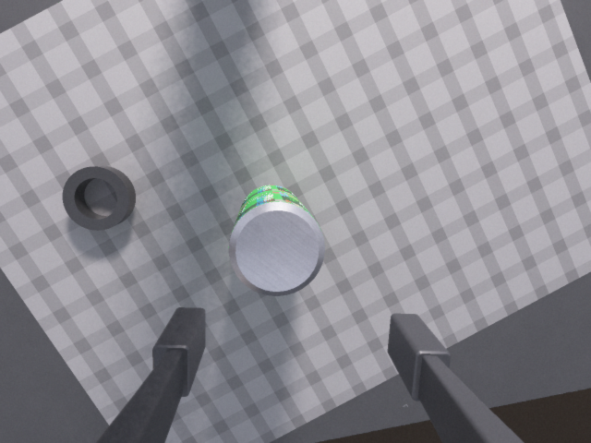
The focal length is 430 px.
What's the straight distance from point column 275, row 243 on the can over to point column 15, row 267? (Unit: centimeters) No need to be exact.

Straight line: 25 centimeters.

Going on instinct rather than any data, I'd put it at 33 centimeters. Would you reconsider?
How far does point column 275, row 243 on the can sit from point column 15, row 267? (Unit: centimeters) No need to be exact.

25 centimeters

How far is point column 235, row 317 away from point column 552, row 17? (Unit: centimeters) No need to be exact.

Estimated: 37 centimeters.

